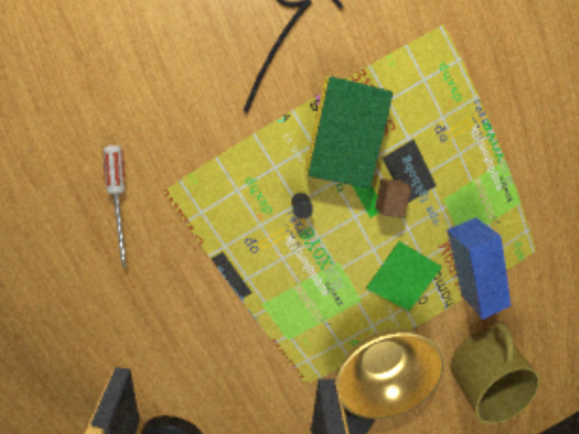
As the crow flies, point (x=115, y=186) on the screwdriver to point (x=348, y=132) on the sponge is 23 centimeters.
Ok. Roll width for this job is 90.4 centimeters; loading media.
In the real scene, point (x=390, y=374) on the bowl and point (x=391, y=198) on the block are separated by 24 centimeters, point to point.
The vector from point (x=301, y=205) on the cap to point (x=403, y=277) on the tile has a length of 15.2 centimeters.
